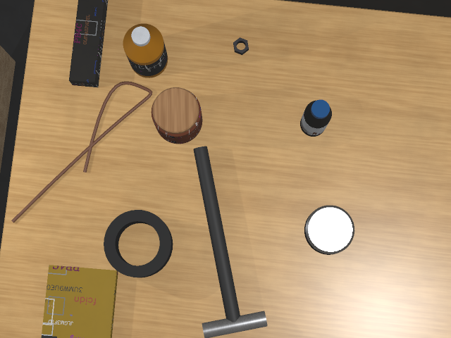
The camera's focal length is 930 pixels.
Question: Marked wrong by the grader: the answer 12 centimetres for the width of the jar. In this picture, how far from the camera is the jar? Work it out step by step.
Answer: Physical span ≈ 8.5 cm
Edges: (151, 115), (201, 115)
Span in the image = 201 - 151 = 50 px
Distance from the camera = focal length × physical span / span in the image = 930 × 8.5 / 50 = 158.1 cm
